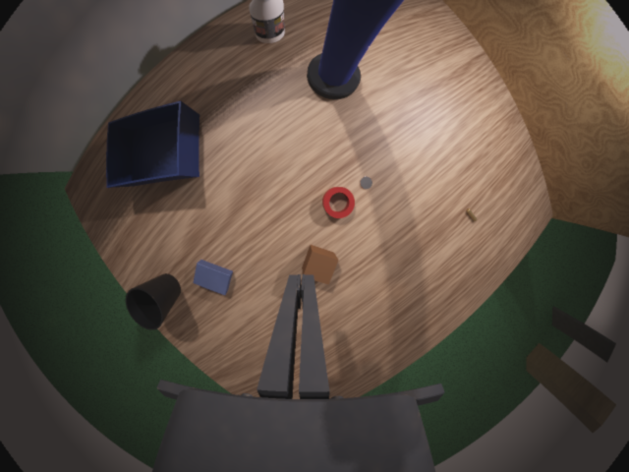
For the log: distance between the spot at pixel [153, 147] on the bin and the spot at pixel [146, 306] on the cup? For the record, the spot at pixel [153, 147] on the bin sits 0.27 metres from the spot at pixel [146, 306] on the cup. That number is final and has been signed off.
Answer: 0.27 metres
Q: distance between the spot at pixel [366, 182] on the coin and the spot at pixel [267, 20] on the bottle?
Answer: roughly 0.297 metres
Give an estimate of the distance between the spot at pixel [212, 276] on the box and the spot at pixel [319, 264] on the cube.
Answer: roughly 0.172 metres
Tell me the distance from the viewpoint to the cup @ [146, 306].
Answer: roughly 0.313 metres
